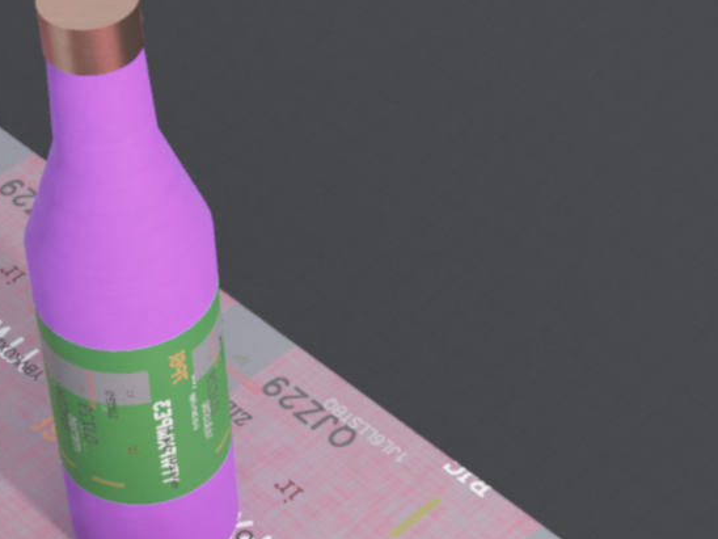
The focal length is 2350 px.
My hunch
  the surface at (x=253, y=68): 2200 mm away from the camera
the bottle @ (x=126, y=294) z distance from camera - 722 mm
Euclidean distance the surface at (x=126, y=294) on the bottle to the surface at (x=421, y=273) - 1337 mm
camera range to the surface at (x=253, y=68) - 2261 mm
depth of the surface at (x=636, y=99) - 2214 mm
